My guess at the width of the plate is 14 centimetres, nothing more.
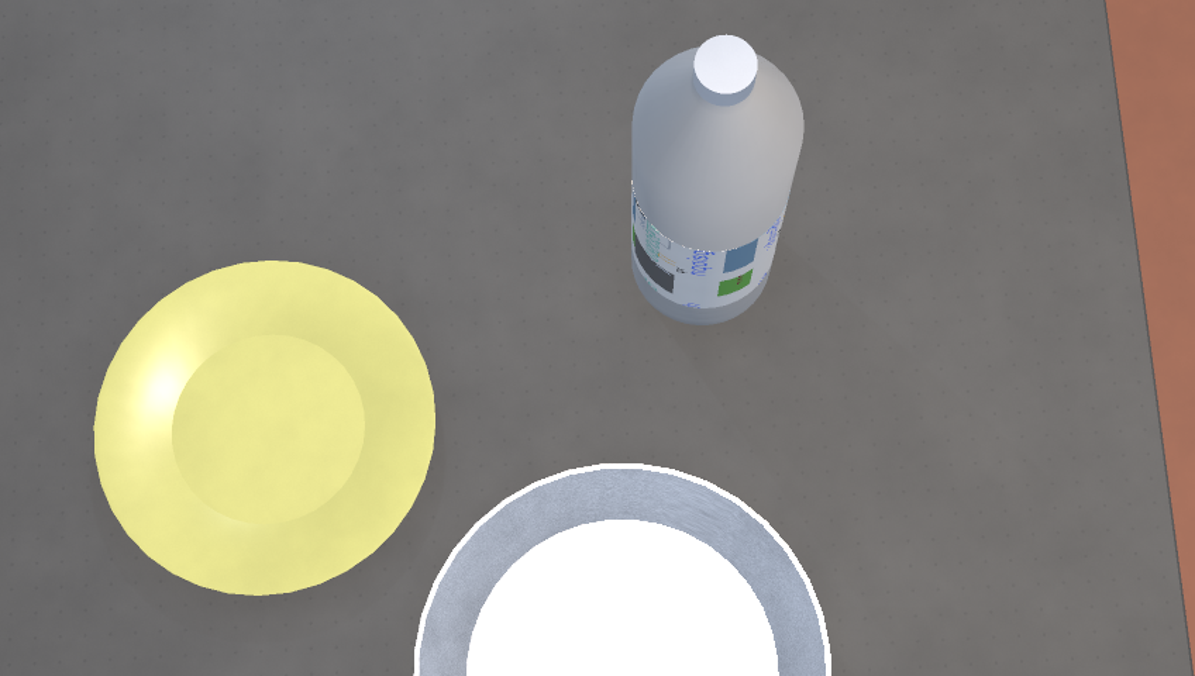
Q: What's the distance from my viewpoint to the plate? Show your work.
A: Physical size ≈ 20.8 cm
Endpoints: (143, 549), (387, 305)
Apparent size = √((387 − 143)² + (549 − 305)²) = 345 px
Focal length ≈ 1890 px
Depth = focal length × physical size / apparent size = 1890 × 20.8 / 345 = 113.9 cm
